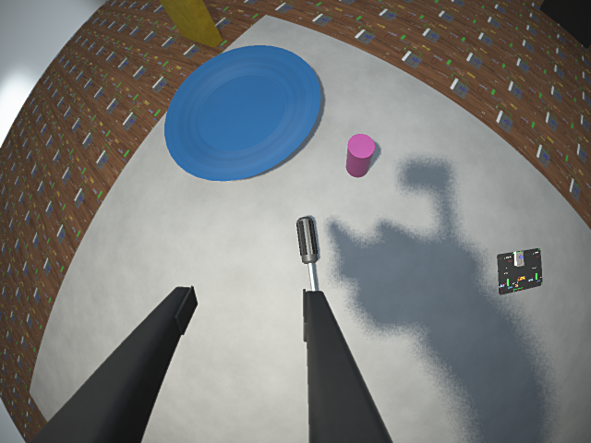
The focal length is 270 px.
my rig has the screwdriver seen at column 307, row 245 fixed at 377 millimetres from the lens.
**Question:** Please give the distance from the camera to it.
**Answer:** 377 millimetres

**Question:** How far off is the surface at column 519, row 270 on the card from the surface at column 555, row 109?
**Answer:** 2487 millimetres

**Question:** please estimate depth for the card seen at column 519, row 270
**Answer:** 338 millimetres

